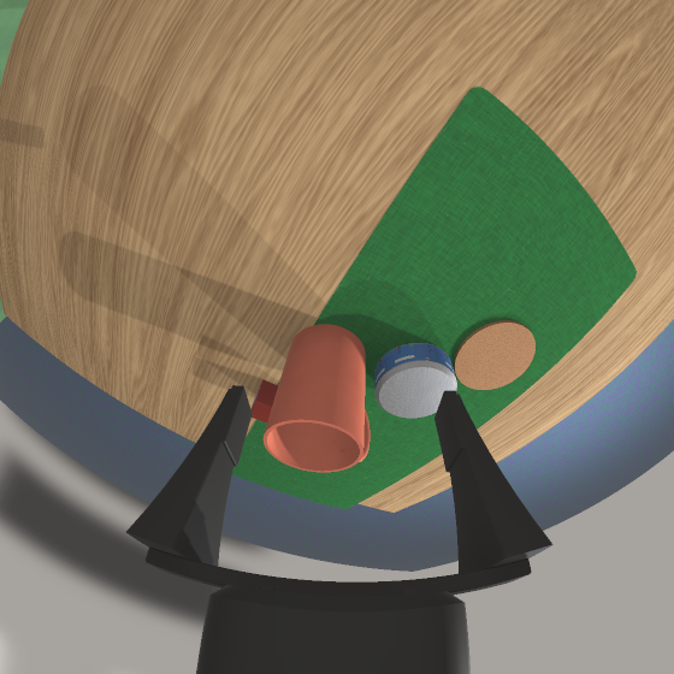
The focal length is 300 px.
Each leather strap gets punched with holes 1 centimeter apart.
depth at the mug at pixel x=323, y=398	21.5 centimeters
